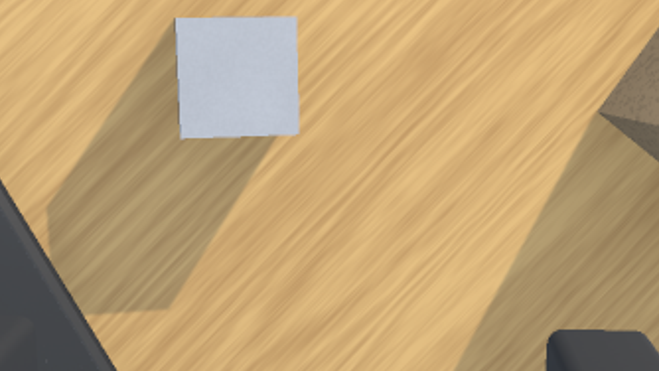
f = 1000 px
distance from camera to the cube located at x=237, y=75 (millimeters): 207
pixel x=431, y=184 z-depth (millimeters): 244
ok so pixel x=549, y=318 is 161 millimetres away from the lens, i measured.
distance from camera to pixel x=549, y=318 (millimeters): 161
